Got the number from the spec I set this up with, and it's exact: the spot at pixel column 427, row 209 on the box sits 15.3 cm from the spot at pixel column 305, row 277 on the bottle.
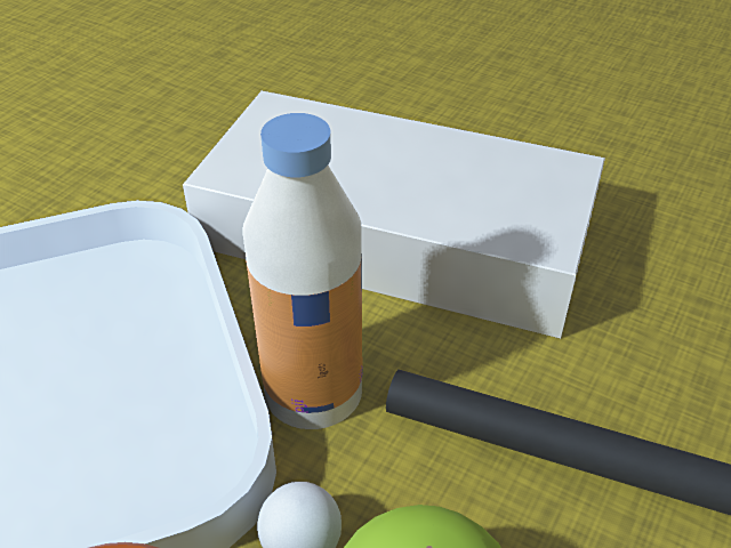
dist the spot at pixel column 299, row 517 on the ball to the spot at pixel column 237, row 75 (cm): 46
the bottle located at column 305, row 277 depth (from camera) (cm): 37.8
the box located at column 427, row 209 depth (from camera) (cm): 51
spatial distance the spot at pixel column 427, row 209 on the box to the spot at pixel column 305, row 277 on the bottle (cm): 15.3
